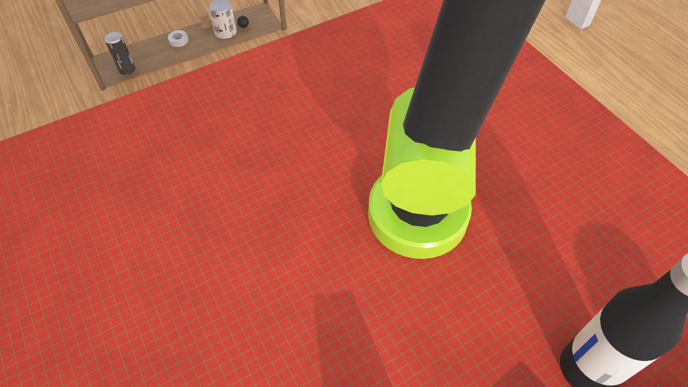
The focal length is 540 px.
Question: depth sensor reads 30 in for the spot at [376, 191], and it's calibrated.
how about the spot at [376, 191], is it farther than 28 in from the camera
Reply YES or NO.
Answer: YES.

